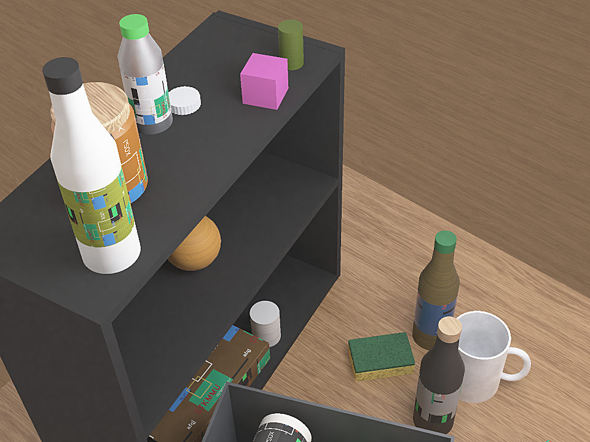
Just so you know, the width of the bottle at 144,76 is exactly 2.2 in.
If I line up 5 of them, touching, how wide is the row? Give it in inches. 11
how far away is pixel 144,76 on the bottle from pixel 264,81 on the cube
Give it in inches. 6.6
